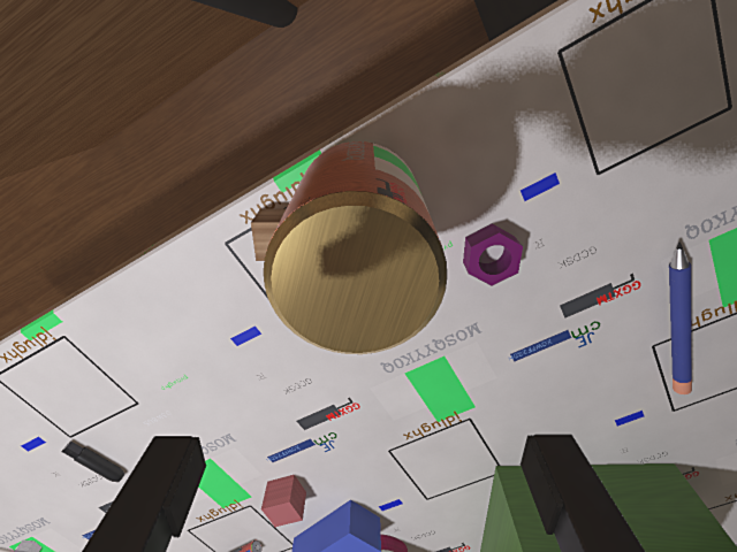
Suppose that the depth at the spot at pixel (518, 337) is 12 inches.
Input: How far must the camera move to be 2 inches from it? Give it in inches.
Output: 10
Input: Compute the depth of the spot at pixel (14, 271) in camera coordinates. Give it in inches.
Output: 50.5
